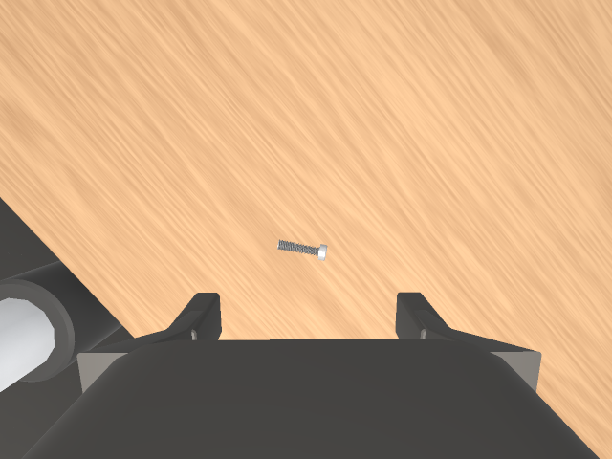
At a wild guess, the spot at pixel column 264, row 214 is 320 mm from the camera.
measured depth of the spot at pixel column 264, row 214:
273 mm
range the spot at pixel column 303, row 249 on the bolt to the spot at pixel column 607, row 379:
261 mm
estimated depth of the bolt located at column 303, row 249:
267 mm
